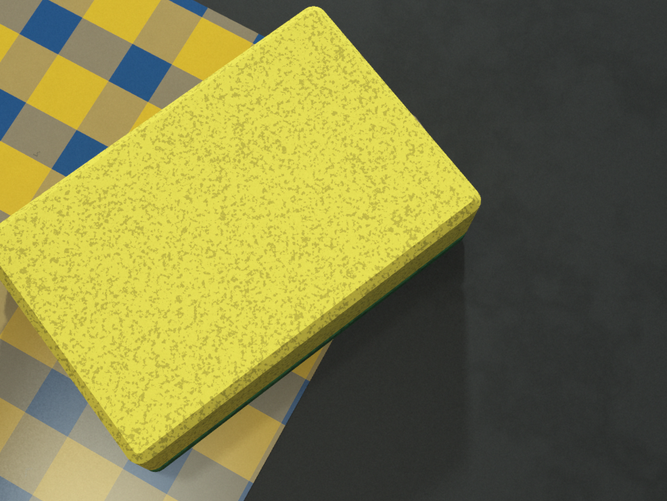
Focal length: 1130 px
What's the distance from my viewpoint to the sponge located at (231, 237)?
Close to 25.2 centimeters.

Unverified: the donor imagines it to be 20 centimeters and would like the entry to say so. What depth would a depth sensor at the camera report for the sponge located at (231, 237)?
Estimated at 25.2 centimeters.

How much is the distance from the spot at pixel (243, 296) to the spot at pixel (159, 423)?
~3.3 centimeters

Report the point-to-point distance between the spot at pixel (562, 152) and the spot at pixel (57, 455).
~14.6 centimeters

